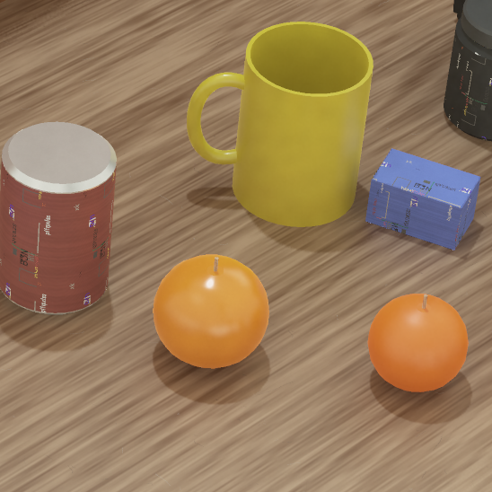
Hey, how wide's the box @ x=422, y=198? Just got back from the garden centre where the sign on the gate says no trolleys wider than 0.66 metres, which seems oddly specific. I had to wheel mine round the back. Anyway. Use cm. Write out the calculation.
Distance from the camera ~ 202.2 cm
Edge pixels: (371, 182), (473, 215)
Apparent size = sqrt((473 - 371)**2 + (215 - 182)**2) = 107 px
Focal length ~ 2900 px
True size = distance from the camera * apparent size / focal length = 202.2 * 107 / 2900 = 7.5 cm
